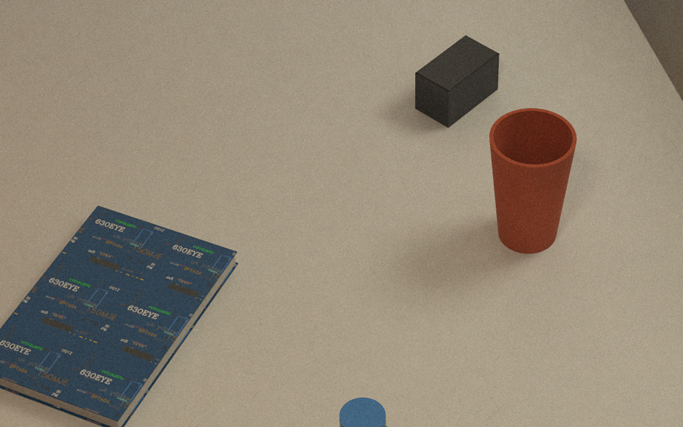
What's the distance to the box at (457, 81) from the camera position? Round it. 156 centimetres.
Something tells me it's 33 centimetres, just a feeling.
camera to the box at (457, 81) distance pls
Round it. 156 centimetres.
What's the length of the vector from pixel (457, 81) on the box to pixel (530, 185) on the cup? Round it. 18 centimetres.
